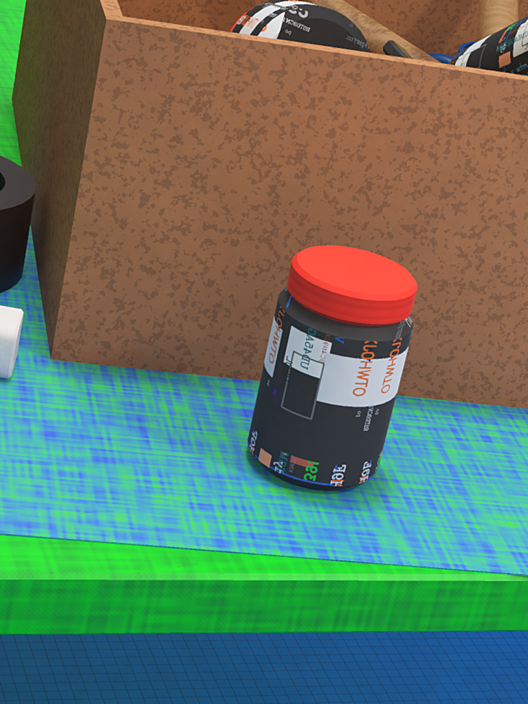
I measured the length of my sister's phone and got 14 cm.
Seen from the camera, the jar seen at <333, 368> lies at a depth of 80 cm.
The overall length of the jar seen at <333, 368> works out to 10.9 cm.
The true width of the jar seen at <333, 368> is 6 cm.
